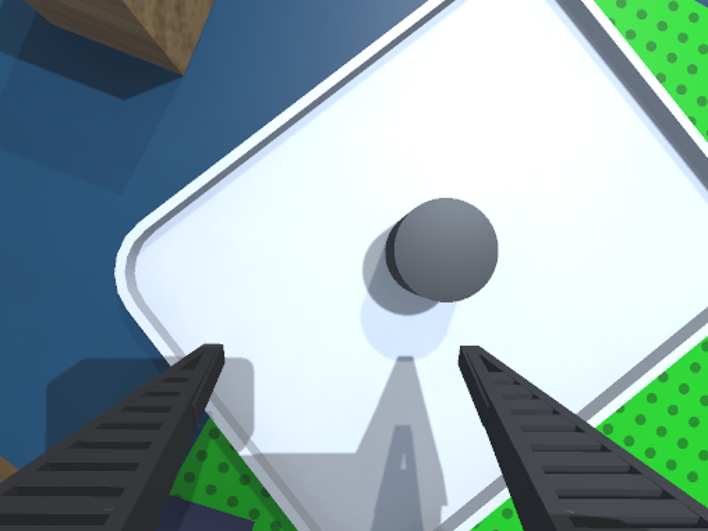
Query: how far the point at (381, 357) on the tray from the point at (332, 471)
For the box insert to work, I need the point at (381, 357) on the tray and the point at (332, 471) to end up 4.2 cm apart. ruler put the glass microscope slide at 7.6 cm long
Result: 5 cm
